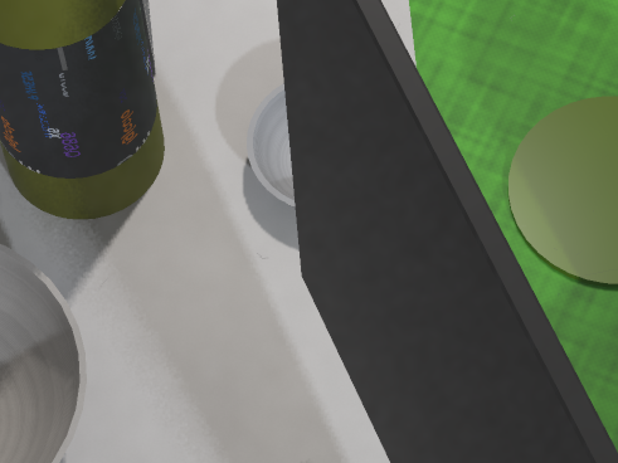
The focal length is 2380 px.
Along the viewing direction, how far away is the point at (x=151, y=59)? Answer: 1.165 m.
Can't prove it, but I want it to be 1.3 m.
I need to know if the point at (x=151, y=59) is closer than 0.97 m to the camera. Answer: No.
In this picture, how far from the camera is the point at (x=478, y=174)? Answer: 1.147 m.
